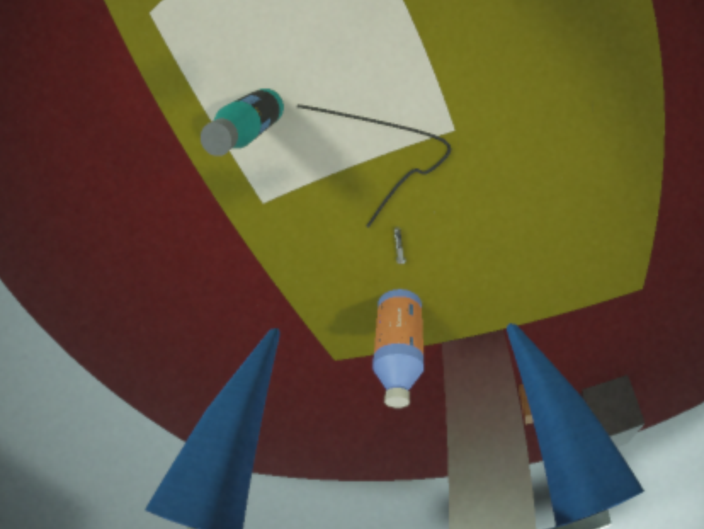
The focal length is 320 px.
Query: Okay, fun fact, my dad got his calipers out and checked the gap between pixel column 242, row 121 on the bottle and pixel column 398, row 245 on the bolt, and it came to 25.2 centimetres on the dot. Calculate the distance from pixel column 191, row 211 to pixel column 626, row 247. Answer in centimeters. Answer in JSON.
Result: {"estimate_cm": 149.4}
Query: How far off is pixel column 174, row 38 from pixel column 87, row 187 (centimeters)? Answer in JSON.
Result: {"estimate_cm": 156.2}
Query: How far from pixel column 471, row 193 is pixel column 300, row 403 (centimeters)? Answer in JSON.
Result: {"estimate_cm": 240}
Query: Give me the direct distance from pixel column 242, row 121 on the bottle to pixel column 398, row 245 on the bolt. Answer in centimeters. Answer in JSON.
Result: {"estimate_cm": 25.2}
